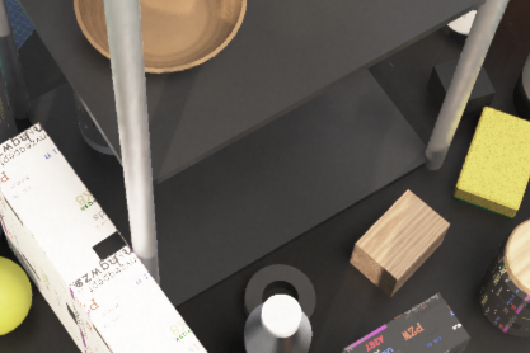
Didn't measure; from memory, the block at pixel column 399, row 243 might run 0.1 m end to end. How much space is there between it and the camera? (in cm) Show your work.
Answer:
Physical span ≈ 8.2 cm
Endpoints: (367, 276), (430, 209)
Apparent span = √((430 − 367)² + (276 − 209)²) = 92 px
Focal length ≈ 1320 px
Distance = focal length × physical span / apparent span = 1320 × 8.2 / 92 = 117.7 cm
